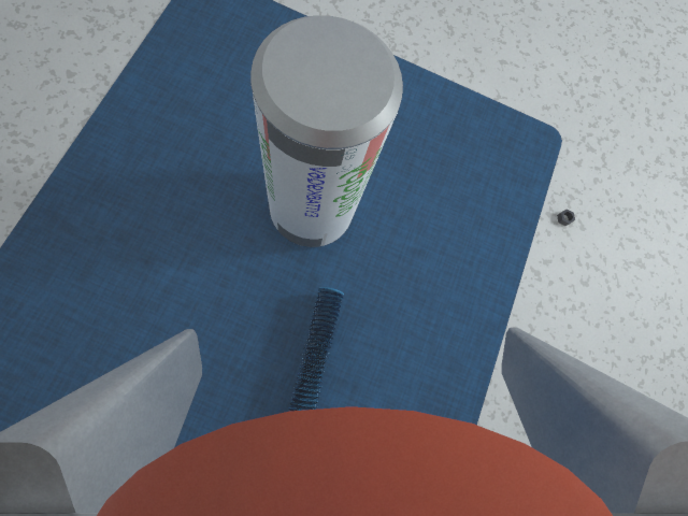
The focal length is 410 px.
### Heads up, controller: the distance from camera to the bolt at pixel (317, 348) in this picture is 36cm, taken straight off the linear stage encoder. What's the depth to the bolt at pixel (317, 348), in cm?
36cm

